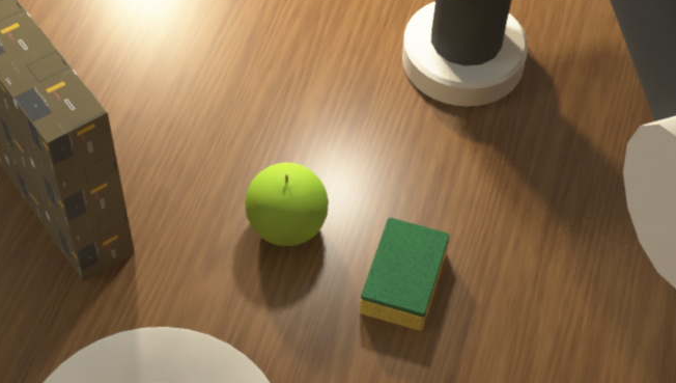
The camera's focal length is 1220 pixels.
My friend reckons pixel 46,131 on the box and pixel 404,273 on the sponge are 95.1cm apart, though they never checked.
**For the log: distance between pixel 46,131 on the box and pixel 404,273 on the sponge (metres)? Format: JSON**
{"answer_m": 0.342}

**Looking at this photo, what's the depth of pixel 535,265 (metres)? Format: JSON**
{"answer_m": 1.134}

